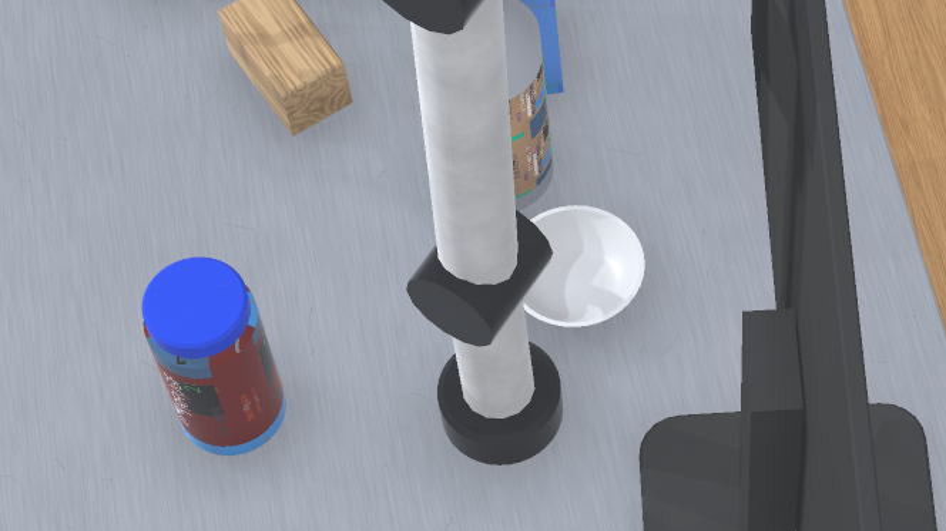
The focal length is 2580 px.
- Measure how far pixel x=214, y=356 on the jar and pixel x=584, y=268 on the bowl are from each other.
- Estimated: 26 centimetres.
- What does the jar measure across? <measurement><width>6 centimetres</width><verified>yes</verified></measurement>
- 6 centimetres, as you mentioned.
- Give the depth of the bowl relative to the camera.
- That's 156 centimetres.
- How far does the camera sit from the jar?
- That's 140 centimetres.
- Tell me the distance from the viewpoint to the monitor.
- 127 centimetres.
